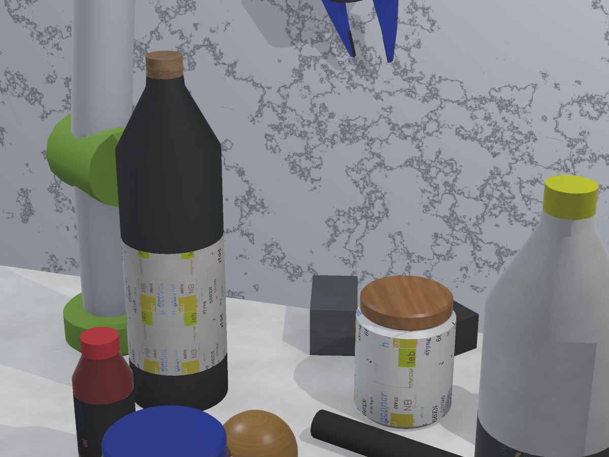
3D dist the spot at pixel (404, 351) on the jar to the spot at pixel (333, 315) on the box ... 6 in
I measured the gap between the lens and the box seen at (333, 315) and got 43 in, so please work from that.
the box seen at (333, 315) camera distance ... 43 in
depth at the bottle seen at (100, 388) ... 35 in
